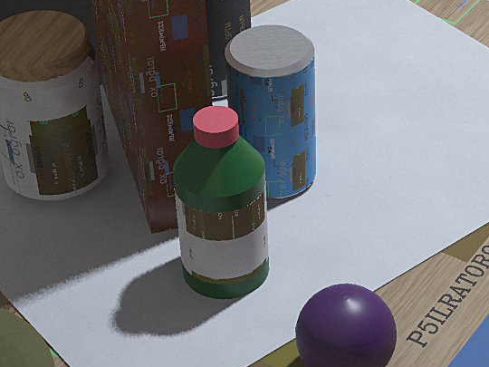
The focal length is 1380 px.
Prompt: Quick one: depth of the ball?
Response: Maybe 87.4 cm.

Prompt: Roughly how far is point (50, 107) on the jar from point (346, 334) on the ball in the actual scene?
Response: approx 29 cm

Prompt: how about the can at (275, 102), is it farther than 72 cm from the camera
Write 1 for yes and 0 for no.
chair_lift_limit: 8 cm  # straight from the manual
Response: 1

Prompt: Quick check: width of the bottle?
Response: Around 6.1 cm across.

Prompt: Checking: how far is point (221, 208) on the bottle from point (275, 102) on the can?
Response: roughly 11.1 cm

